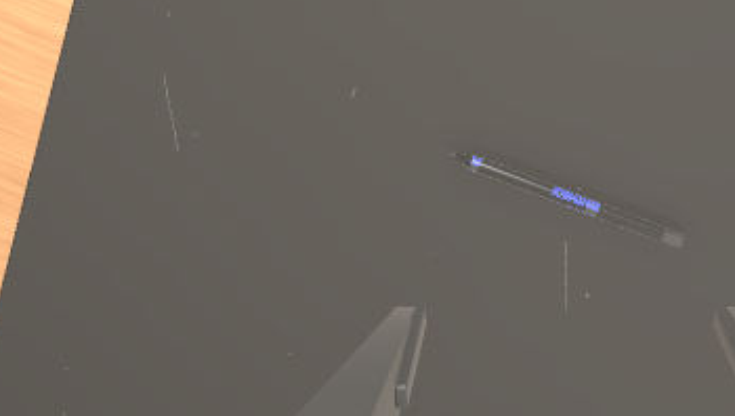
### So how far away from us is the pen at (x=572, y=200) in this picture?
Roughly 368 millimetres.

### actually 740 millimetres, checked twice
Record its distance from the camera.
740 millimetres.

